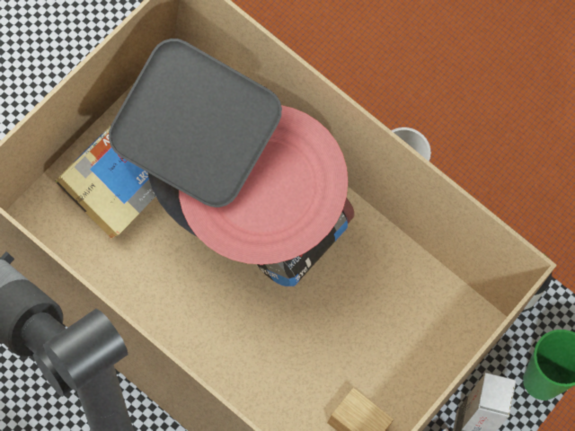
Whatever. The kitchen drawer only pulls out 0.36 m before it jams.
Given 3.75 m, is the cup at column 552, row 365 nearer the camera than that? yes
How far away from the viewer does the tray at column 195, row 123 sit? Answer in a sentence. It's 2.31 m away.
